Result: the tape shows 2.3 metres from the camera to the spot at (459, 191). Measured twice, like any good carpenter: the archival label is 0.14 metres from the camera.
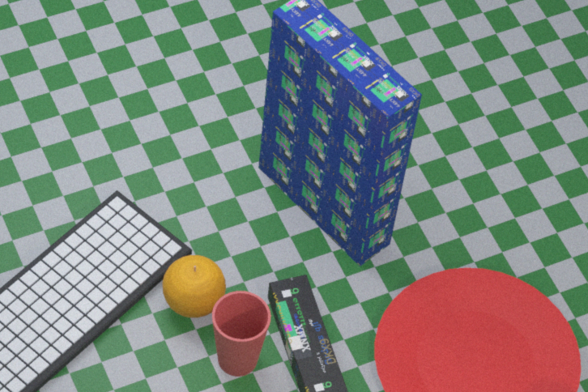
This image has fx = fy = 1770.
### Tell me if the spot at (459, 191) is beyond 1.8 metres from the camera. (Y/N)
Y

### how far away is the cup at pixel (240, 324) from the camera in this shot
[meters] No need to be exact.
2.1 metres

